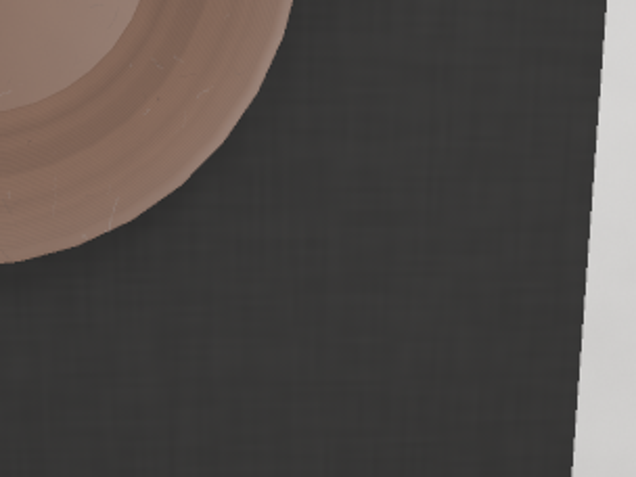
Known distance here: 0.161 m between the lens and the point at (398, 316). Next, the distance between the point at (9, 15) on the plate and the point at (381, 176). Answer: Roughly 0.079 m
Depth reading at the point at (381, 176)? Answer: Roughly 0.155 m
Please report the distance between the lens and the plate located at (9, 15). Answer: Roughly 0.139 m
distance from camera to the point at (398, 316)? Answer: 0.161 m
